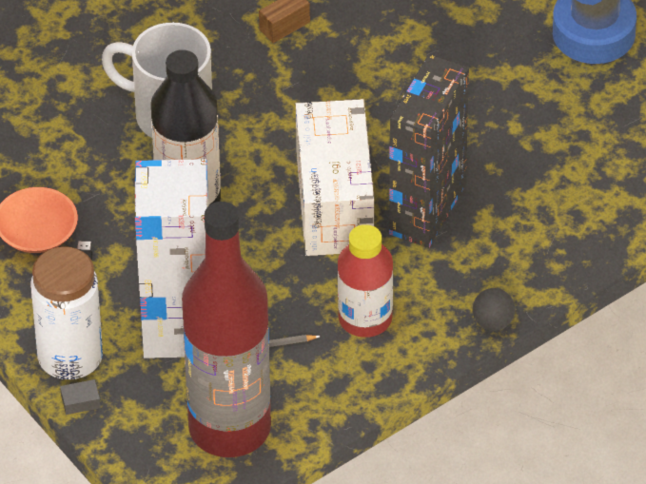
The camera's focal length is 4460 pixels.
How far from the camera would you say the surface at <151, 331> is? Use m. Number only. 4.12
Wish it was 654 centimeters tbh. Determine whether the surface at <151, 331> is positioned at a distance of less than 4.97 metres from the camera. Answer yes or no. Yes
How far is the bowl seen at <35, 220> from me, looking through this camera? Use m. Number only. 4.26
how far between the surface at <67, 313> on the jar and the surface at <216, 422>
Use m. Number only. 0.17
